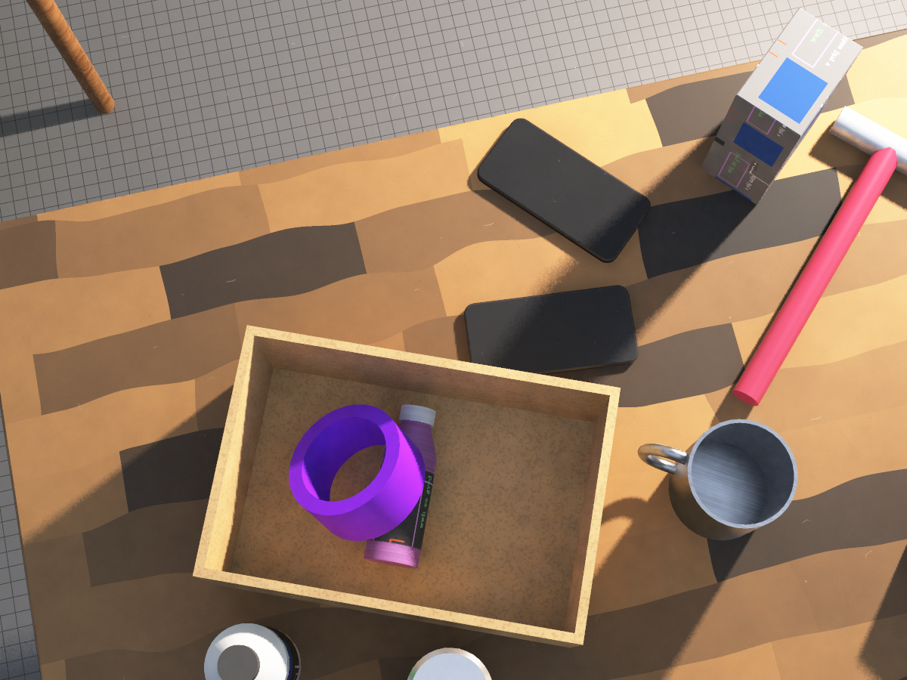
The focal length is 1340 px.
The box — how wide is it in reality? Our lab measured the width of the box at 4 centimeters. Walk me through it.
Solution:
Actual size ~ 4.0 cm (given)
No estimate is needed, so the answer is 4.0 cm.
